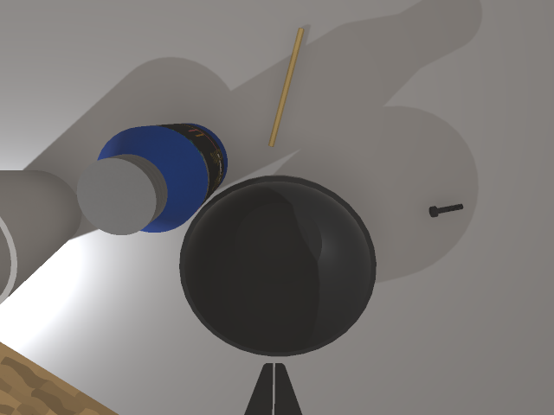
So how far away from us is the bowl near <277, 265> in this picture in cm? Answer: ~24.4 cm
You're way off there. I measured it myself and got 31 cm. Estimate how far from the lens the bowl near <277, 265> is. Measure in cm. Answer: 31 cm
